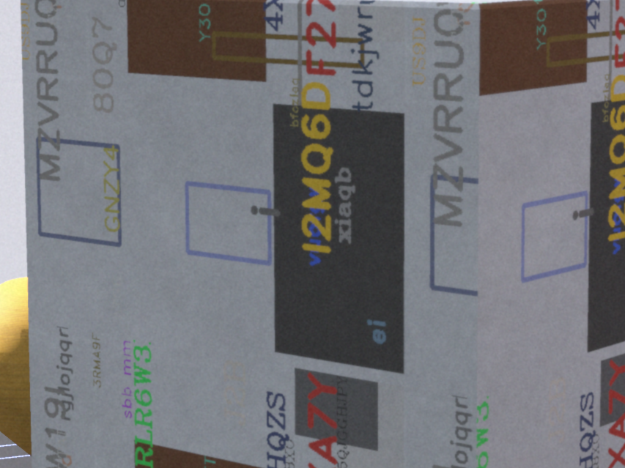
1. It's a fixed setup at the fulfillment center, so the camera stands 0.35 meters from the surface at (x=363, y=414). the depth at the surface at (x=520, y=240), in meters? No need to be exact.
0.34
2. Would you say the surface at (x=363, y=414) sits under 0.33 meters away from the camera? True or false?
False
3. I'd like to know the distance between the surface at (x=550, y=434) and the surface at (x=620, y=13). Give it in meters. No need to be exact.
0.07
